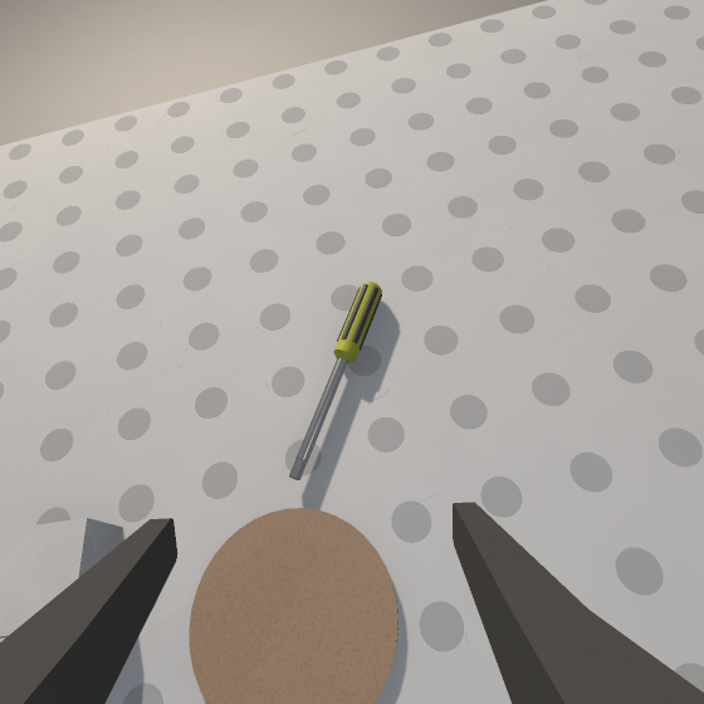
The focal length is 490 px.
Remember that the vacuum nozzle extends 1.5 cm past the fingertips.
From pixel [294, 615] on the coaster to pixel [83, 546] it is 10 cm.
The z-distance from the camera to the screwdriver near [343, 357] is 26.8 cm.
